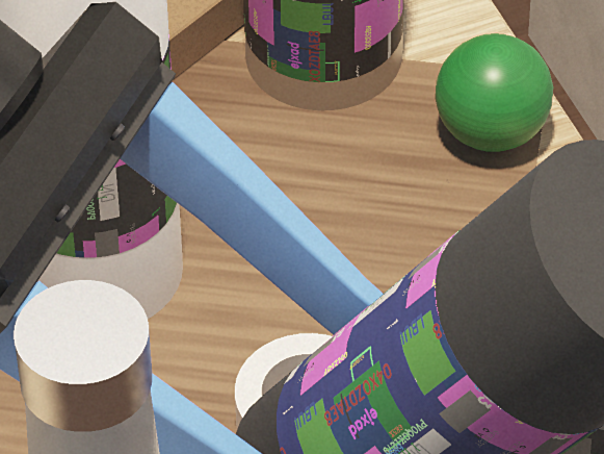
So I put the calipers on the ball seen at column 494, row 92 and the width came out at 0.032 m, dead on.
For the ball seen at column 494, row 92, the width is 0.032 m.
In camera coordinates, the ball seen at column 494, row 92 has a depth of 0.827 m.
